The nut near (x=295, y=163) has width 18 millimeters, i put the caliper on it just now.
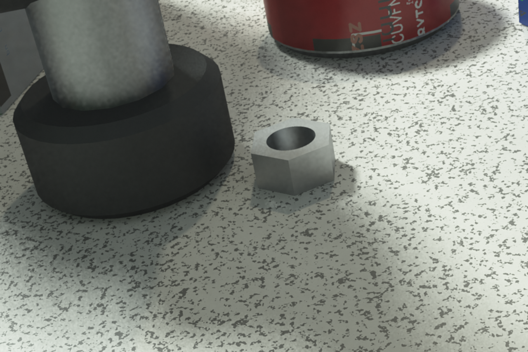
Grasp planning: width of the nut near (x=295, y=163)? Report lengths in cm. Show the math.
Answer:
Actual size ≈ 1.8 cm (as stated)
No estimate is needed, so the answer is 1.8 cm.
